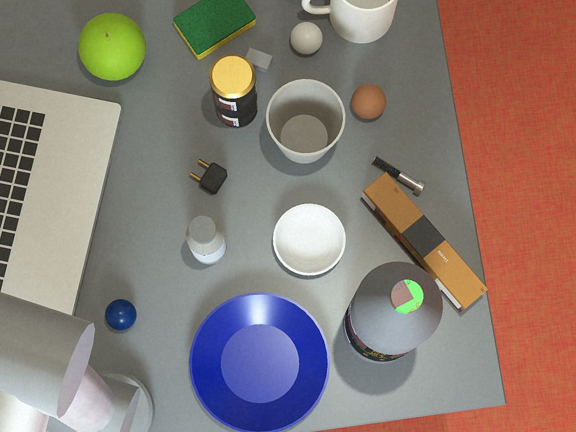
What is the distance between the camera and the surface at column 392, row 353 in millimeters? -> 1206
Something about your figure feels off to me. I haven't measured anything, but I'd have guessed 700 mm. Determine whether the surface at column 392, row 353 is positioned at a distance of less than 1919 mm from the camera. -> Yes.
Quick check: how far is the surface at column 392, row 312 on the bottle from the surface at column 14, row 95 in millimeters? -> 592
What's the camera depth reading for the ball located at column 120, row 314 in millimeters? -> 1343
